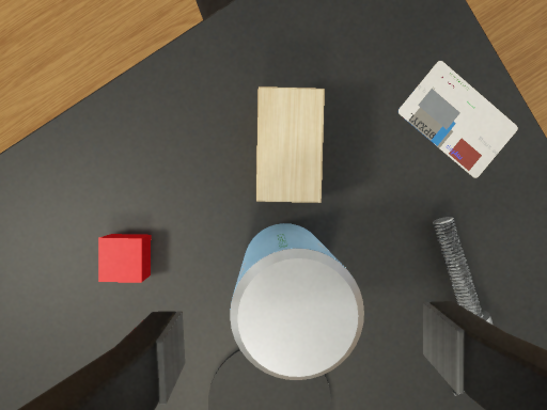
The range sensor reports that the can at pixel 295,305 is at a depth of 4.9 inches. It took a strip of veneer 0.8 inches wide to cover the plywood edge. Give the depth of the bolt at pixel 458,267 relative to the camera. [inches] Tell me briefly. The depth is 8 inches.
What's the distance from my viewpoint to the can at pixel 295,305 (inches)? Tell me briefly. Based on your figure, 4.9 inches.
